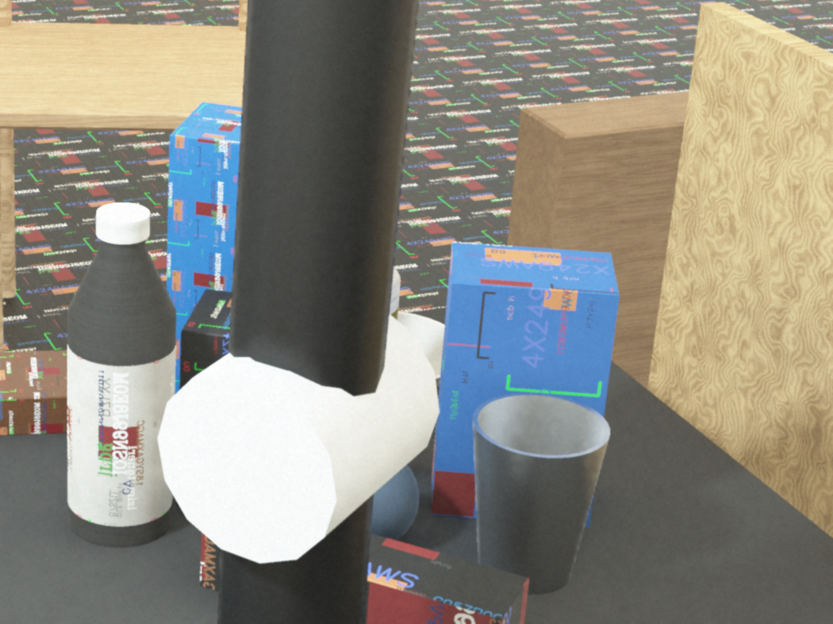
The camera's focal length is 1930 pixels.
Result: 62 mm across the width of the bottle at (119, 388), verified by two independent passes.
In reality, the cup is 68 mm wide.
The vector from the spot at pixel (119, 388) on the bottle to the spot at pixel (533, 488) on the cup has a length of 242 mm.
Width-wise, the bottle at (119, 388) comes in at 62 mm.
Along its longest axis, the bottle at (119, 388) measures 209 mm.
